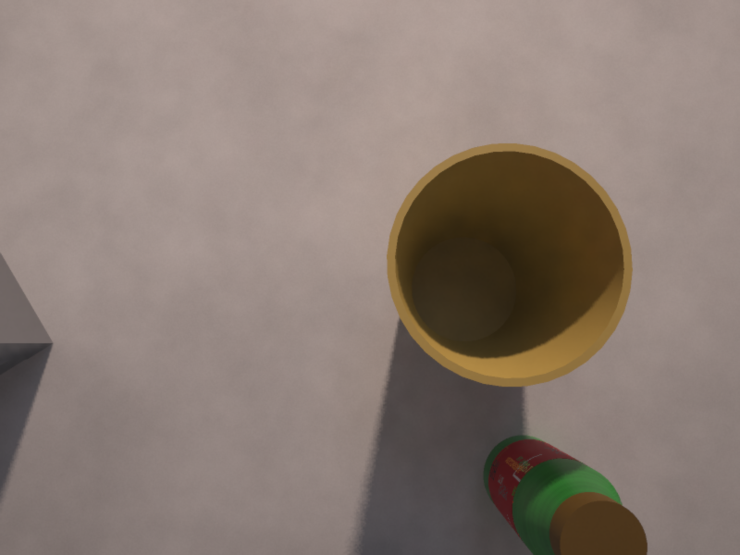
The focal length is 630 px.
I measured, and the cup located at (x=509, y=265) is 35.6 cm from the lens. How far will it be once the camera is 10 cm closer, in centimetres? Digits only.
25.6

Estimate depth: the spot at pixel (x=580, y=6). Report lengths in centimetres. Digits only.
37.6

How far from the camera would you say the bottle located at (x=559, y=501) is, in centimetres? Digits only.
24.7

